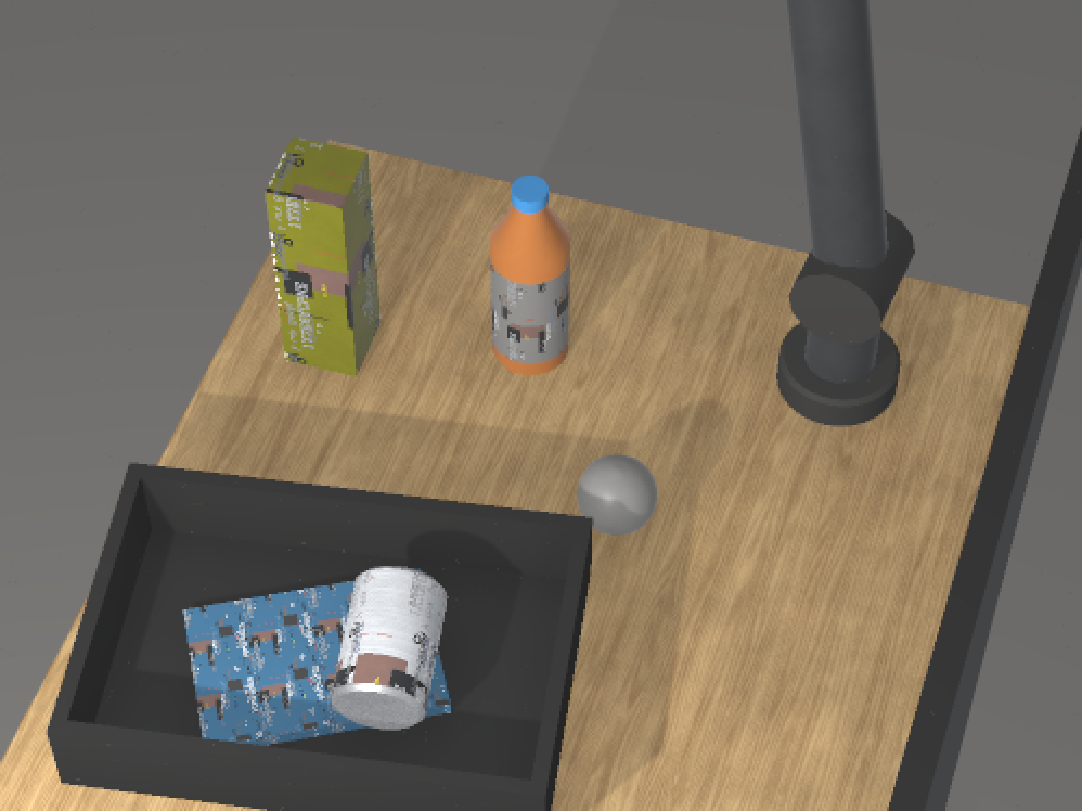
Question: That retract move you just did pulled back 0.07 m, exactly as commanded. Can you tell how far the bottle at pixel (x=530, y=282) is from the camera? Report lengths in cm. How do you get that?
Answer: Actual size ≈ 6.5 cm
Edge pixels: (491, 275), (569, 275)
Size in pixels = 569 − 491 = 78 px
Focal length ≈ 2570 px
Depth = focal length × actual size / size in pixels = 2570 × 6.5 / 78 = 214.2 cm
